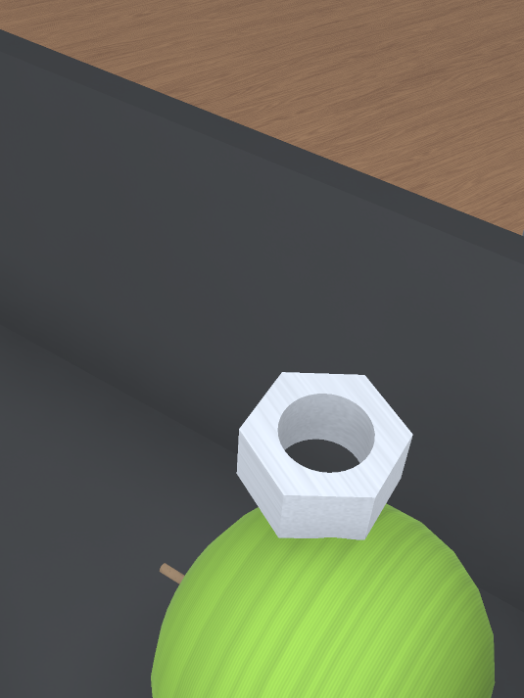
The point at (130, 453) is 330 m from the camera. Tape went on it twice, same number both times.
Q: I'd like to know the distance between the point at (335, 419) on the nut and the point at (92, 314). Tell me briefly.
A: I get 139 mm.
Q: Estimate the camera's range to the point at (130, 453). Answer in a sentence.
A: It looks closer to 331 mm, so I'd double-check that 330 m.
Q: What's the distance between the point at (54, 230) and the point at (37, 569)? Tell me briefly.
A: Looks like 108 mm.
